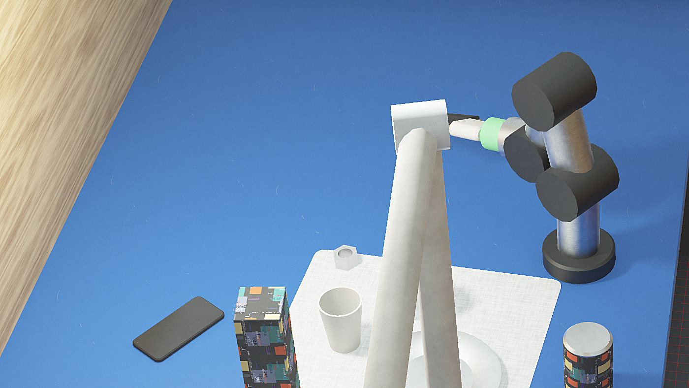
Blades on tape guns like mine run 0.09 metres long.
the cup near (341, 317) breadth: 0.06 metres
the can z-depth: 2.86 metres
